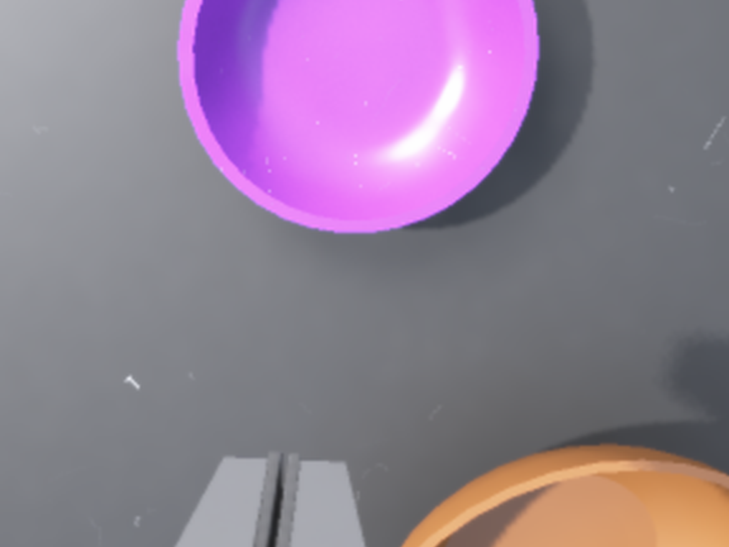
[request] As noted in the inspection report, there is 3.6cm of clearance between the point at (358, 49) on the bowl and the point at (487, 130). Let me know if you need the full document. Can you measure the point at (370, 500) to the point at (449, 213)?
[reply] 9.3cm.
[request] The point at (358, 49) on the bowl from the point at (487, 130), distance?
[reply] 3.6cm.
